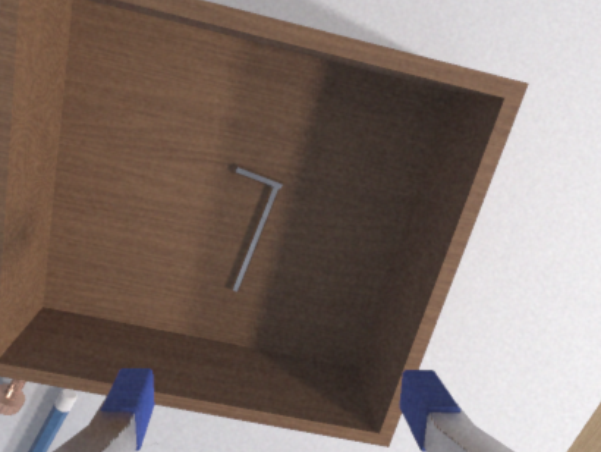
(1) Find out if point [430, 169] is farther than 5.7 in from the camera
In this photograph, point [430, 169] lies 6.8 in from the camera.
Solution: yes
